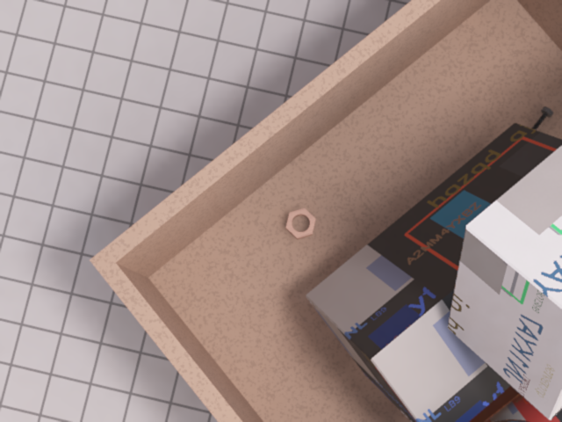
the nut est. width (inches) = 0.7
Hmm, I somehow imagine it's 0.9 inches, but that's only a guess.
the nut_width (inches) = 0.7
